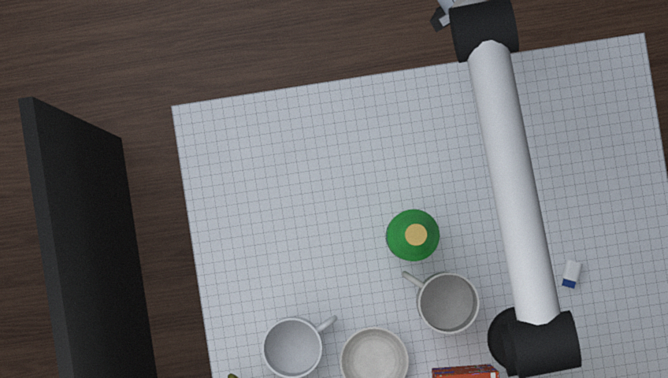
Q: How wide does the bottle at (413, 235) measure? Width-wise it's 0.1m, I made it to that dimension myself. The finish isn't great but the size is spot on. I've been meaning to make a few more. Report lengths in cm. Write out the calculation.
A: Actual size = 10.0 cm, as given
No estimate is needed, so the answer is 10.0 cm.
